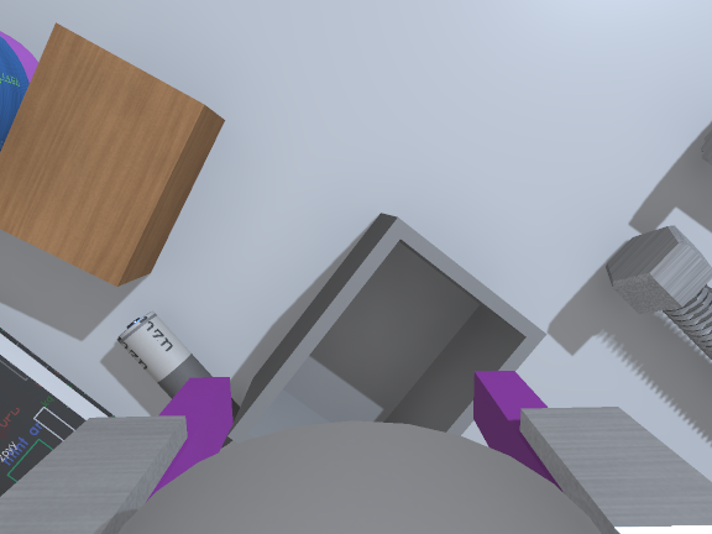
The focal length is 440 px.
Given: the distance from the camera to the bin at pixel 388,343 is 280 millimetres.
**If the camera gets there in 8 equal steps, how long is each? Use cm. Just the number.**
3.5

